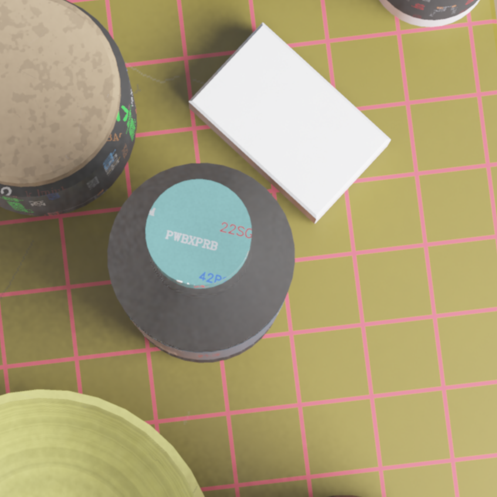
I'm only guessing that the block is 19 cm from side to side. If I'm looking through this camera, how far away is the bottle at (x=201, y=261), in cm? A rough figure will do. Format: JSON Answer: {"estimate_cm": 70}
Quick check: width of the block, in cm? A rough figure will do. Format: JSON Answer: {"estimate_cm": 4}
